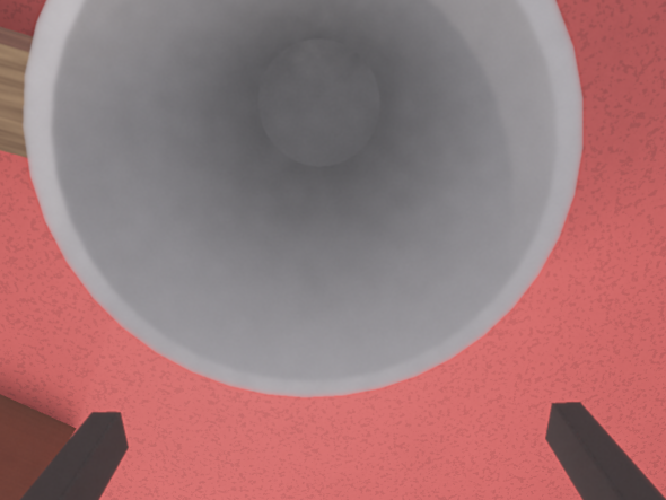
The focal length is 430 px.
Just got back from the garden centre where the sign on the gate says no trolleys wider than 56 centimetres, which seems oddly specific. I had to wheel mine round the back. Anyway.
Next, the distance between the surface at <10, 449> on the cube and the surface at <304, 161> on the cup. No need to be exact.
17 centimetres
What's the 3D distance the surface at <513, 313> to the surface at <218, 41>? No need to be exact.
15 centimetres
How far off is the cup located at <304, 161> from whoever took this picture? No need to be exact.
15 centimetres
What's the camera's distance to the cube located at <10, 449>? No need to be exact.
18 centimetres
